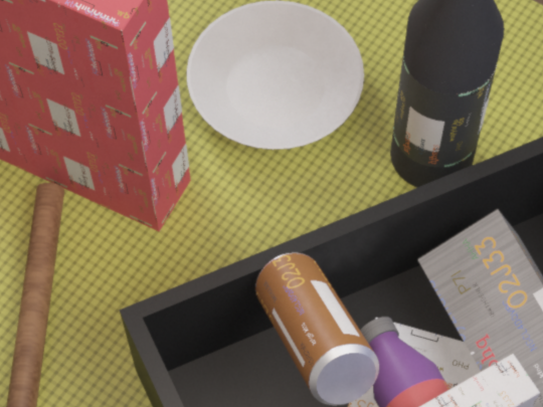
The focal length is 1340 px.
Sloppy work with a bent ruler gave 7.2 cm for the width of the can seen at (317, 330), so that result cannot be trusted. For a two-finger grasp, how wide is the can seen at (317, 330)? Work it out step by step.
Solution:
Distance ≈ 96.7 cm
Edge pixels: (285, 345), (346, 311)
Apparent span = sqrt((346 - 285)^2 + (345 - 311)^2) = 70 px
True span = distance * apparent span / focal length = 96.7 * 70 / 1340 = 5.1 cm
